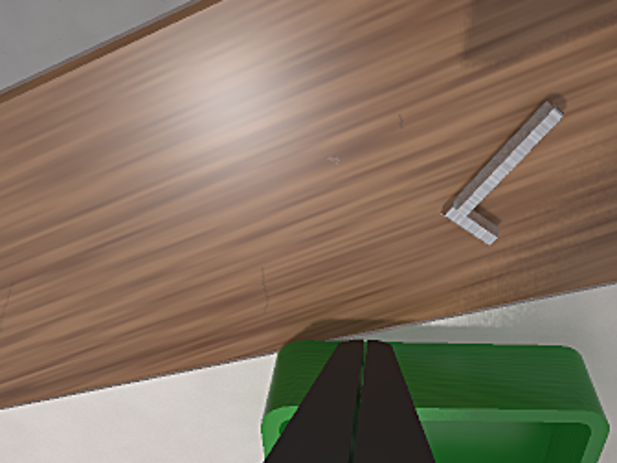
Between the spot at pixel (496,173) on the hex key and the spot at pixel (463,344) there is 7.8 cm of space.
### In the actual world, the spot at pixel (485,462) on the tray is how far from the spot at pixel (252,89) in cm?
19.4 cm.

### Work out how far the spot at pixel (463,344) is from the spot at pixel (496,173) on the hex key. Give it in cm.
7.8 cm.

